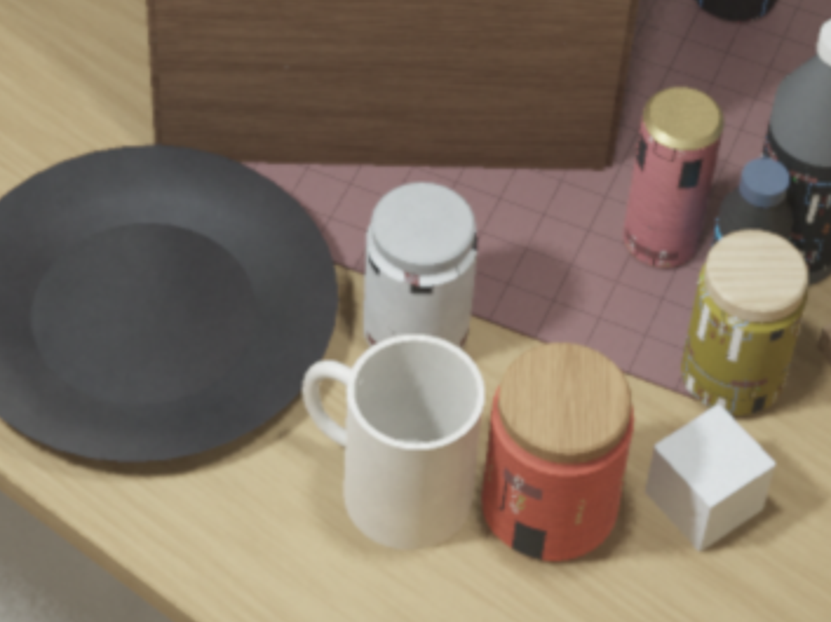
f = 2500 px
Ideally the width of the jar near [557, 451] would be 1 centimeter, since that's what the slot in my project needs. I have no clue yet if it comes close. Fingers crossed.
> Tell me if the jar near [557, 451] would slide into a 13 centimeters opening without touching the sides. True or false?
True
